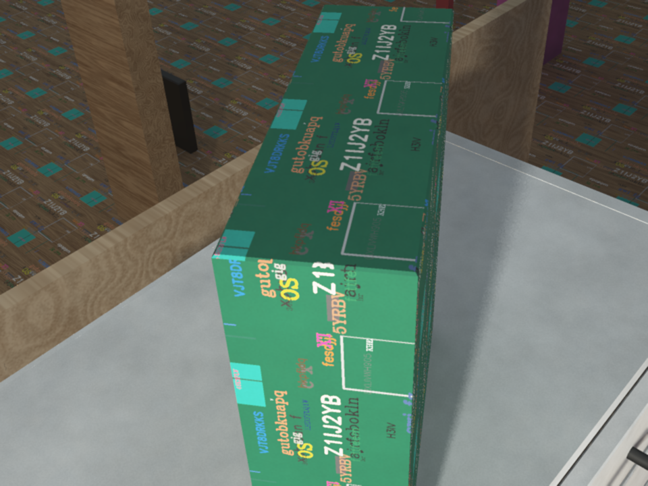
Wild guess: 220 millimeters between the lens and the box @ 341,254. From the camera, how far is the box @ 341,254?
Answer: Roughly 211 millimeters from the viewpoint.
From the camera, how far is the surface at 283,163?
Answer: About 246 millimeters.
